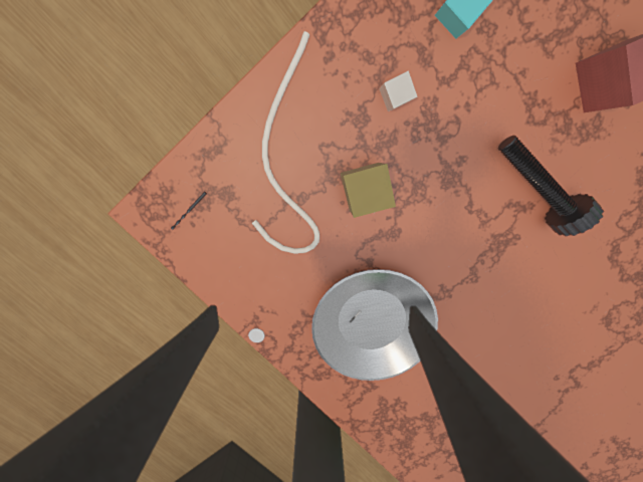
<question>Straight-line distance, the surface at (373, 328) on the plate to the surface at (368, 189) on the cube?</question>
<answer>Approx. 0.195 m</answer>
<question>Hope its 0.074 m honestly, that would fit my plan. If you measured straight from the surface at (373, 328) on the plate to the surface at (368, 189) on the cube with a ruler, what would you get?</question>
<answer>Approx. 0.195 m</answer>
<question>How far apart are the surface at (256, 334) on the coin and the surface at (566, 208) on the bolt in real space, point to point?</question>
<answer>Approx. 0.395 m</answer>
